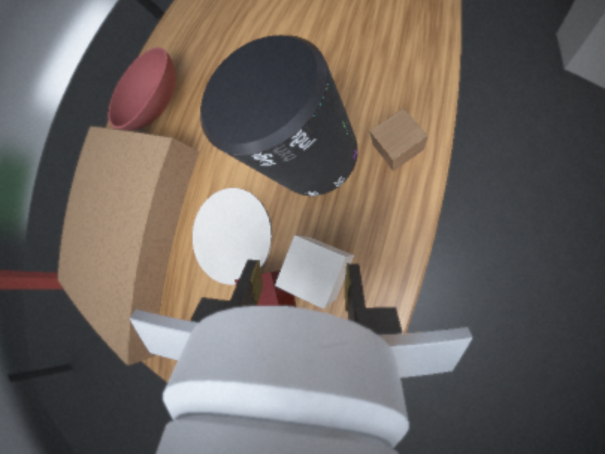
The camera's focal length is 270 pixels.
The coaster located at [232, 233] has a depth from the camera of 23.8 cm.
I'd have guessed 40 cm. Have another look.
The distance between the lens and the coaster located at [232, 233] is 23.8 cm.
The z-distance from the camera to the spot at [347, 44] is 22.1 cm.
